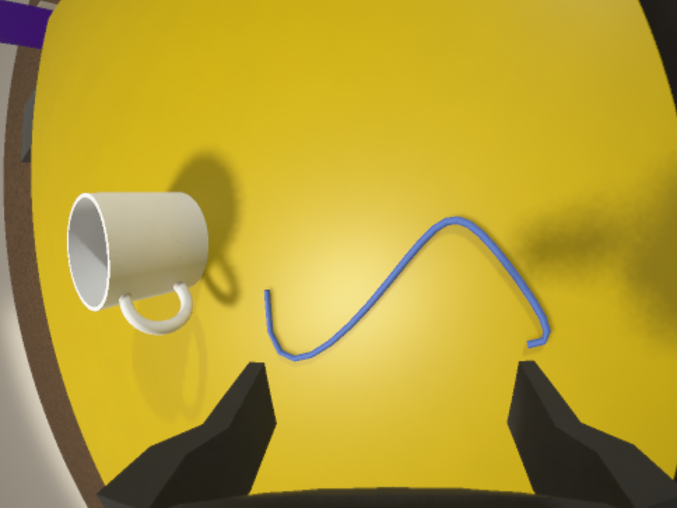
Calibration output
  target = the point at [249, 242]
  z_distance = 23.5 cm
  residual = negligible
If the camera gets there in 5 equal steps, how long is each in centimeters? 4.7
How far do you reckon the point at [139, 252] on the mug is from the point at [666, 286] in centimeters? 28.7
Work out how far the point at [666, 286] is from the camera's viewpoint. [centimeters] 12.3
